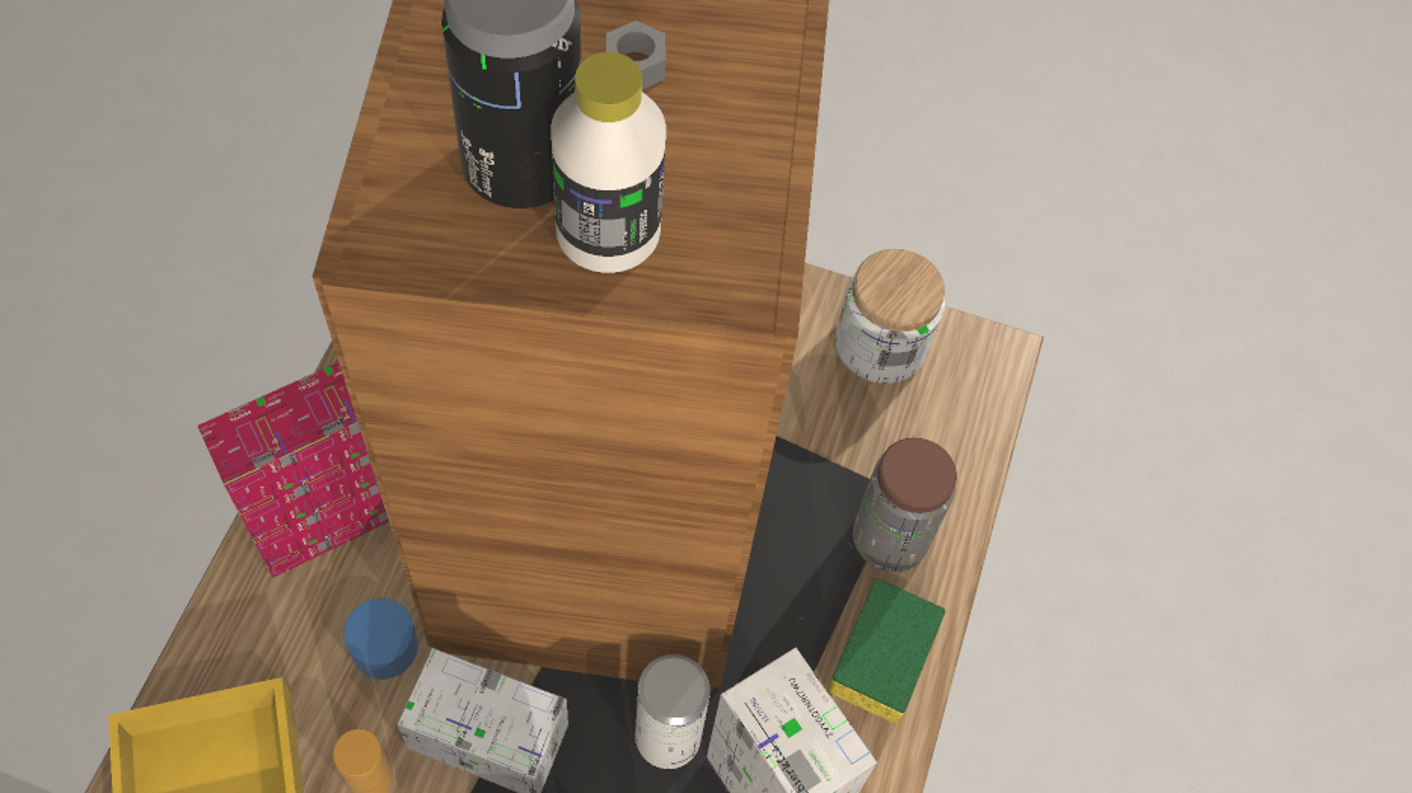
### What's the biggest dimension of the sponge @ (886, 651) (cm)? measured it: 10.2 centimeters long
10.2 centimeters

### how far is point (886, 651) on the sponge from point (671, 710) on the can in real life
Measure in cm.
21.8 centimeters

